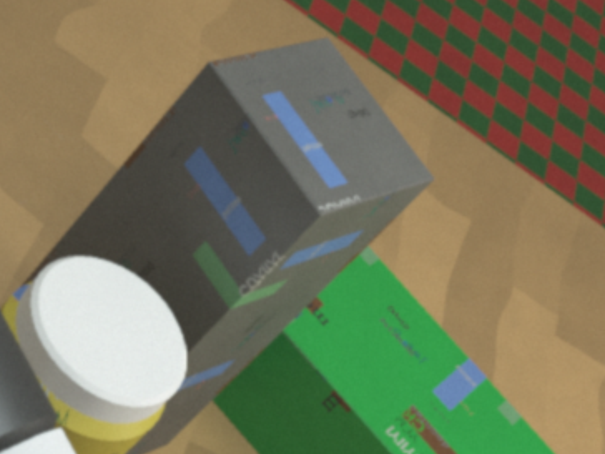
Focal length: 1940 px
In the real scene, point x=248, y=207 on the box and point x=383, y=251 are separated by 342 mm, point to point.
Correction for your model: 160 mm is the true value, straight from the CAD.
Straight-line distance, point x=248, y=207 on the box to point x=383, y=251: 160 mm.
